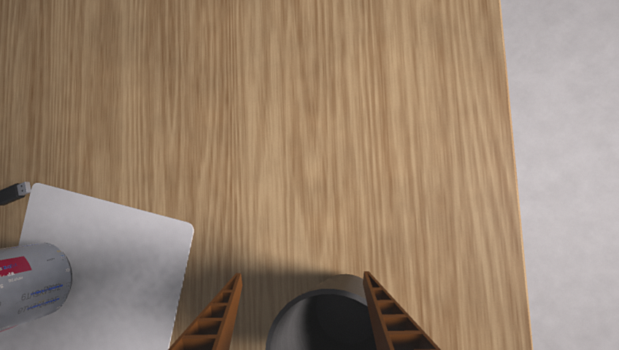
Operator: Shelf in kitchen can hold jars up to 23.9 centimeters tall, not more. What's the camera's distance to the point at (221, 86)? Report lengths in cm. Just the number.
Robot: 28
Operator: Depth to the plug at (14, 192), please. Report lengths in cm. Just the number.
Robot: 31.5
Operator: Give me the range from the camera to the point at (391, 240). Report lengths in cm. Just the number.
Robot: 23.5
